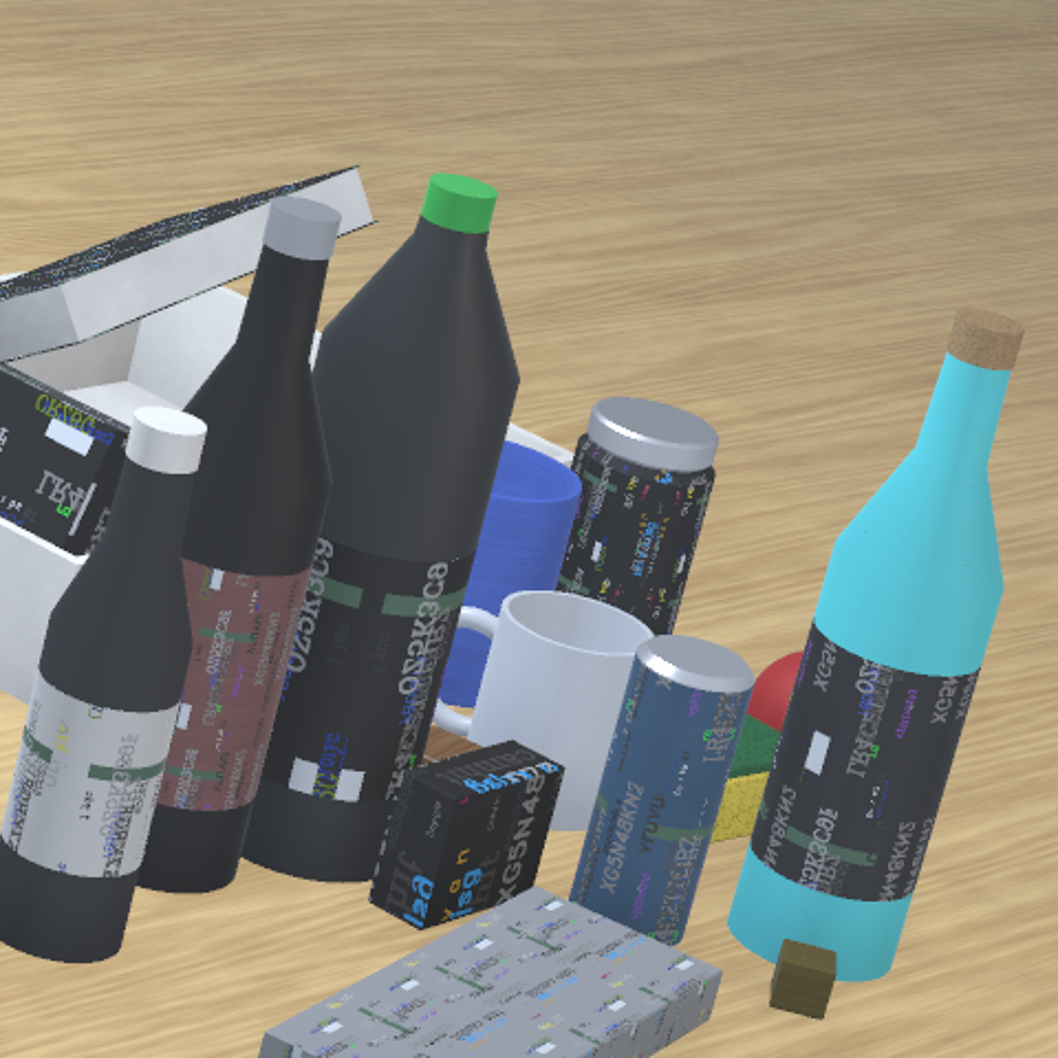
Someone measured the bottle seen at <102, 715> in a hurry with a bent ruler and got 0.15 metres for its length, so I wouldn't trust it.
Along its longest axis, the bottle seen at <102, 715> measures 0.24 metres.
